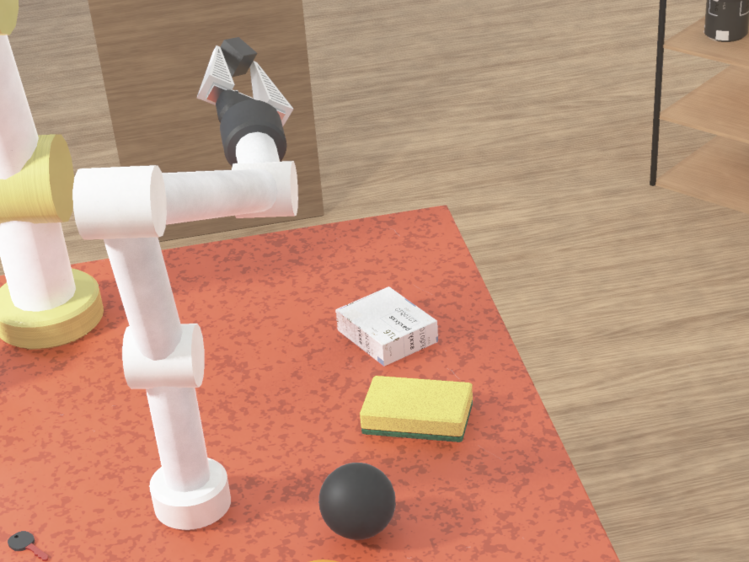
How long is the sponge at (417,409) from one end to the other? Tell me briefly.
Looks like 102 millimeters.
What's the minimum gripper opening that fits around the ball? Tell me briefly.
Around 65 millimeters, I'd say.
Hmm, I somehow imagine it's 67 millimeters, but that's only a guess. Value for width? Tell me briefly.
Roughly 65 millimeters.
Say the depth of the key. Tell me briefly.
Estimated at 1264 millimeters.
